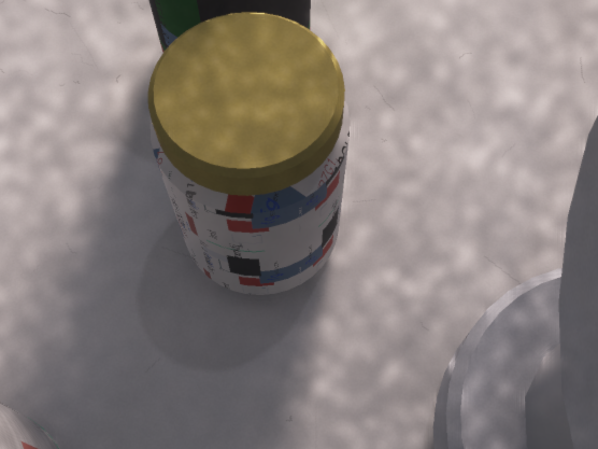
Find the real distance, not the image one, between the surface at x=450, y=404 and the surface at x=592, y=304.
The 3D distance between the surface at x=450, y=404 and the surface at x=592, y=304 comes to 4.3 inches.
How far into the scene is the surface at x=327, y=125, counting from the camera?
In camera coordinates, the surface at x=327, y=125 has a depth of 8.6 inches.
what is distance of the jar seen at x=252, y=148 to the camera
The camera is separated from the jar seen at x=252, y=148 by 8.5 inches.
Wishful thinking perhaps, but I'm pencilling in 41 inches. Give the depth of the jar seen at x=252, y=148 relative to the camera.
The z-distance from the camera to the jar seen at x=252, y=148 is 8.5 inches.
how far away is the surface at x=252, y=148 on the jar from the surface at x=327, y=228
Going straight from the surface at x=252, y=148 on the jar to the surface at x=327, y=228 covers 2.6 inches.
